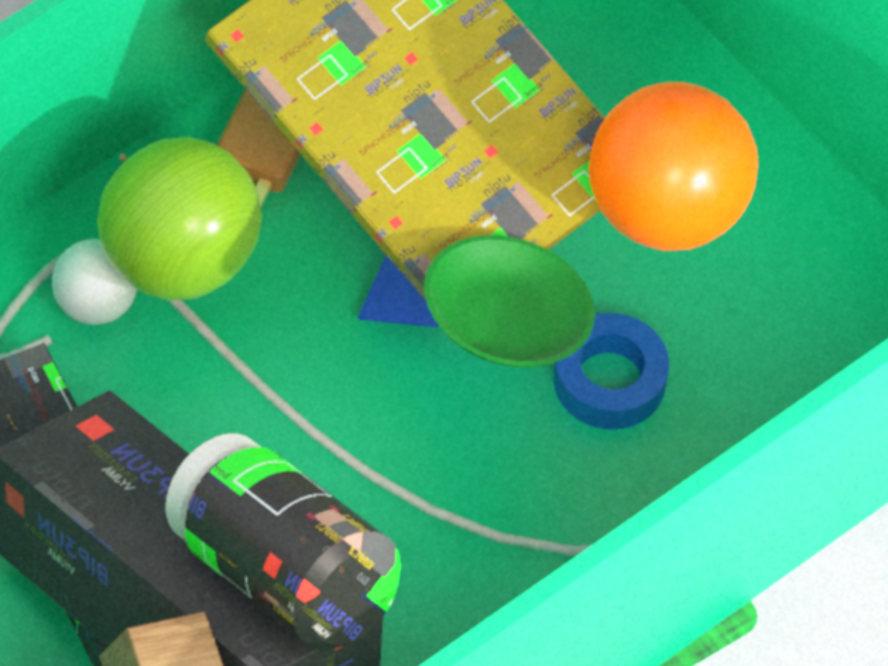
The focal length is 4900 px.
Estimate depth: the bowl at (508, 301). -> Around 236 centimeters.
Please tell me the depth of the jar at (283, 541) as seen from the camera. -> Around 221 centimeters.
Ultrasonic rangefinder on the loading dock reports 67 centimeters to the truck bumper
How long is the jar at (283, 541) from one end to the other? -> Around 12 centimeters.
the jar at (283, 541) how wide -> Around 6 centimeters.
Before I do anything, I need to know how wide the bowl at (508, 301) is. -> Around 8 centimeters.
